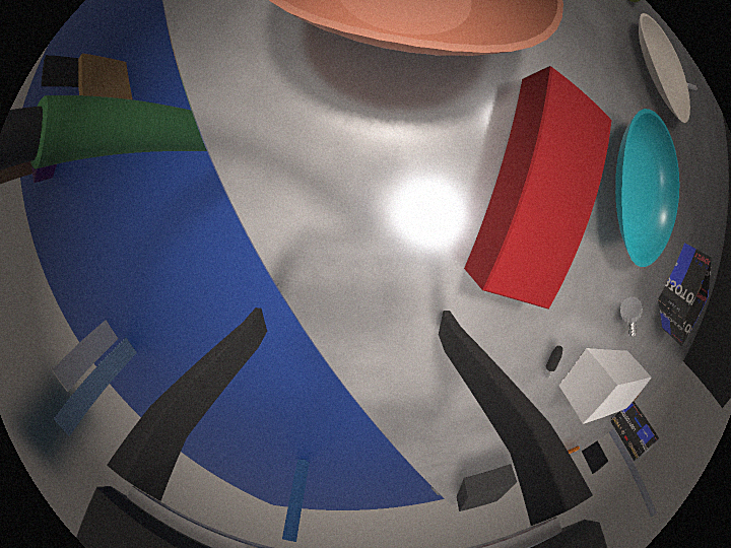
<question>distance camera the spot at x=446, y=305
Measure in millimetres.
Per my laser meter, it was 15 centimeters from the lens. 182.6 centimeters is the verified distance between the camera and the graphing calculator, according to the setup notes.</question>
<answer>150</answer>
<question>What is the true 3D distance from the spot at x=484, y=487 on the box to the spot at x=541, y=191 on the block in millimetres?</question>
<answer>453</answer>
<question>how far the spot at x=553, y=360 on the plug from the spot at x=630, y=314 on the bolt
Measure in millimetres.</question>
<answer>103</answer>
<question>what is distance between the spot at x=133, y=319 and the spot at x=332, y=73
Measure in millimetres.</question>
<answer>2439</answer>
